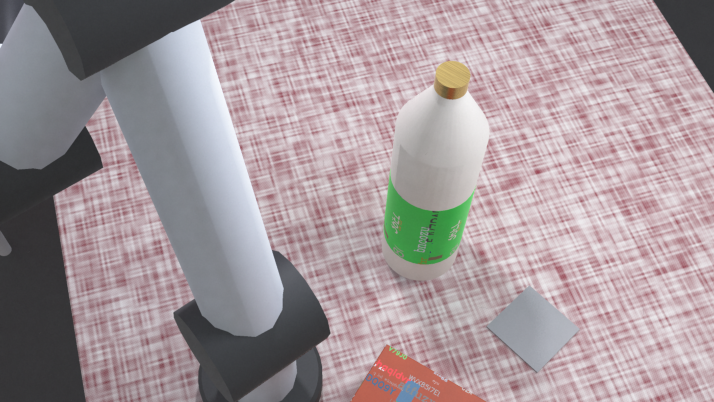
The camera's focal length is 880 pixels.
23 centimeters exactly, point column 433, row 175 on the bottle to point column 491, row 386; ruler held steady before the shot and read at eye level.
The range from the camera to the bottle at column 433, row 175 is 71 centimeters.
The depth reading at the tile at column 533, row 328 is 85 centimeters.
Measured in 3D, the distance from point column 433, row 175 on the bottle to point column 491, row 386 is 23 centimeters.
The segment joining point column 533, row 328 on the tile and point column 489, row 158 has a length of 20 centimeters.
